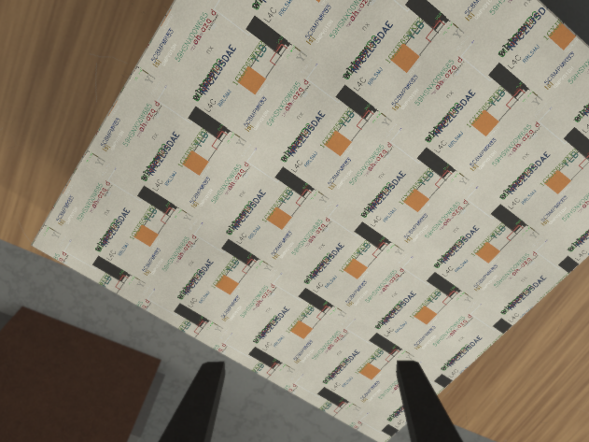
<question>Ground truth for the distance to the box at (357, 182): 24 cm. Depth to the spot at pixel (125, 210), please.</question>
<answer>The camera depth at the spot at pixel (125, 210) is 25.2 cm.</answer>
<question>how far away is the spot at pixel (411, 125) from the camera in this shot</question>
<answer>The range from the camera to the spot at pixel (411, 125) is 22.8 cm.</answer>
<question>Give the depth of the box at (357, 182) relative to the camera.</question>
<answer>The camera is separated from the box at (357, 182) by 24 cm.</answer>
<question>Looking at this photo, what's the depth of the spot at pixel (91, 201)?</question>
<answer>Along the camera's viewing axis, the spot at pixel (91, 201) is 25.1 cm out.</answer>
